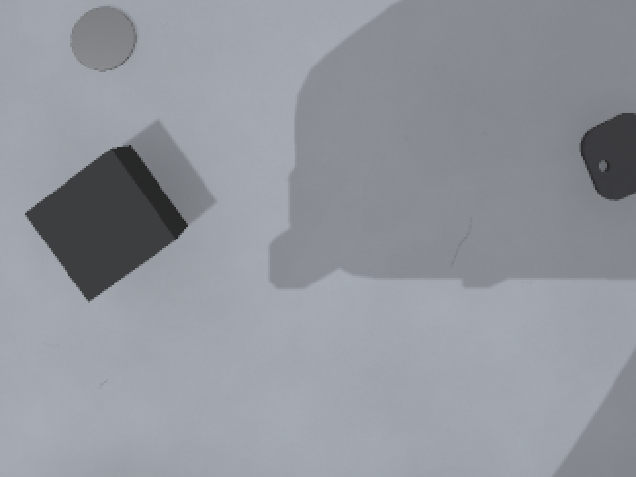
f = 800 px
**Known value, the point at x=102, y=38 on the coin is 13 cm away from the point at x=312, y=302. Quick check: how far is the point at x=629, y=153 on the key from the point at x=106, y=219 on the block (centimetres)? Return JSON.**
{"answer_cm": 20.3}

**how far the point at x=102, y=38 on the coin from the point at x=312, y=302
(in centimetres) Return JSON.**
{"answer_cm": 13}

